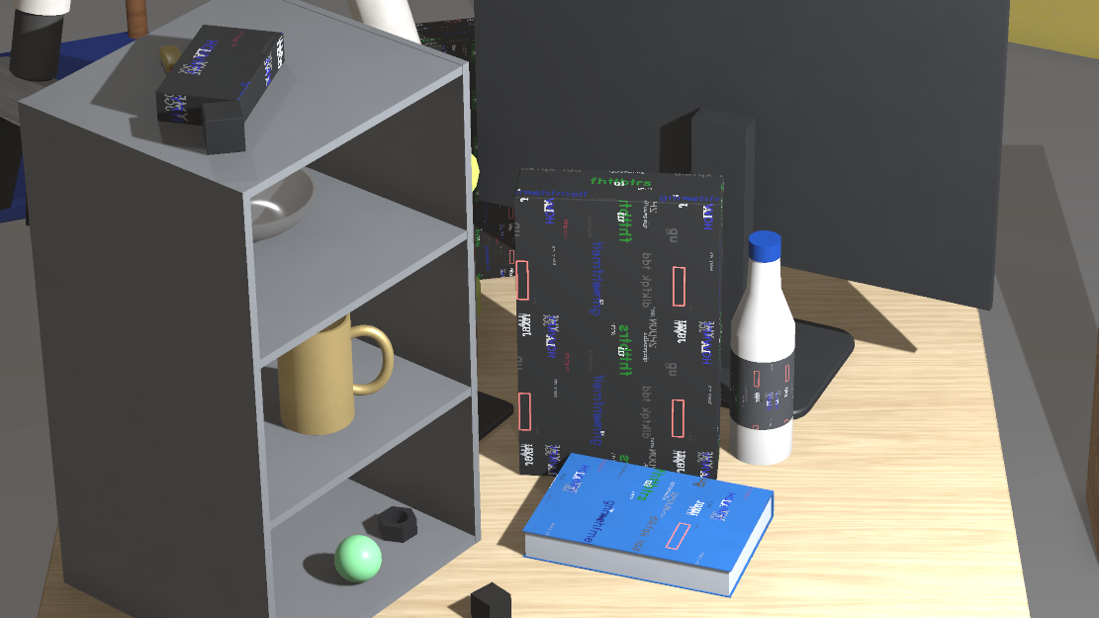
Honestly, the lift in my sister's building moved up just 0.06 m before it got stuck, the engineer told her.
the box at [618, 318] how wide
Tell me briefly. The true width of the box at [618, 318] is 0.19 m.
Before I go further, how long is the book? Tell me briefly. The overall length of the book works out to 0.2 m.
